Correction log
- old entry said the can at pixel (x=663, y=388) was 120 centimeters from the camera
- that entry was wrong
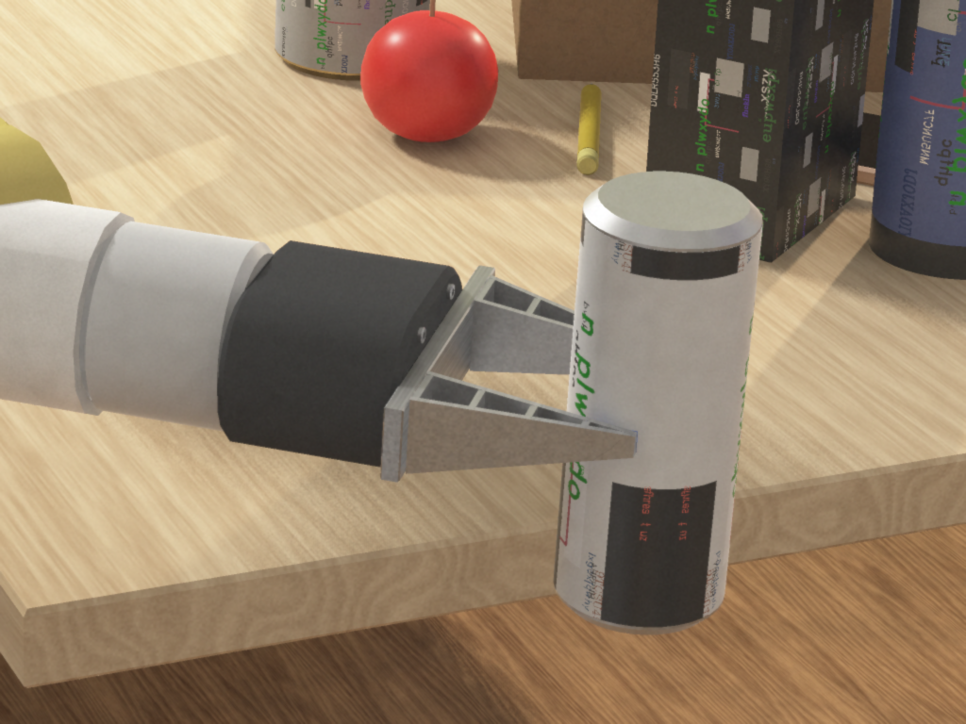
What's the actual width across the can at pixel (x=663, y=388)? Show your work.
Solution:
Depth ≈ 106.5 cm
Edges: (568, 395), (742, 410)
Span in pixels = √((742 − 568)² + (410 − 395)²) = 175 px
Focal length ≈ 3570 px
Actual span = depth × span in pixels ÷ focal length = 106.5 × 175 ÷ 3570 = 5.2 cm
